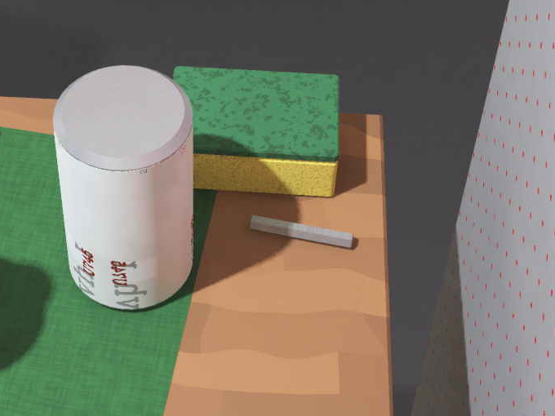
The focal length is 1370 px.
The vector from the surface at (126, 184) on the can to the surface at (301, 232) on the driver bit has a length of 14.3 cm.
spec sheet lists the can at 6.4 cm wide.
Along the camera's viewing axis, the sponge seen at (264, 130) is 74.5 cm out.
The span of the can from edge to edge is 6.4 cm.
